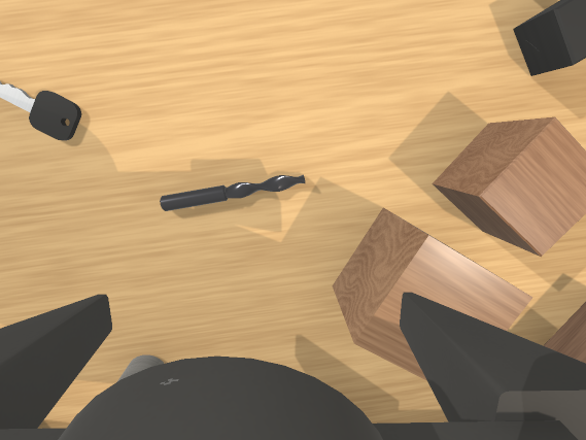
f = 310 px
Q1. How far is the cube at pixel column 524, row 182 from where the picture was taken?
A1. 12.8 cm

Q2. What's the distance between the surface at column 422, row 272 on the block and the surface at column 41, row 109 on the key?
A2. 18.6 cm

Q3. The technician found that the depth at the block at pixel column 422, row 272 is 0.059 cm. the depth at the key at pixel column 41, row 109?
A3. 14.7 cm

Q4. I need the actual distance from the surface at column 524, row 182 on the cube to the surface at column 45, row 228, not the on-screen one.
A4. 22.7 cm

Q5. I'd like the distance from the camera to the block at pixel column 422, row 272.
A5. Roughly 12.3 cm. The 0.059 cm figure must have the wrong number or unit.

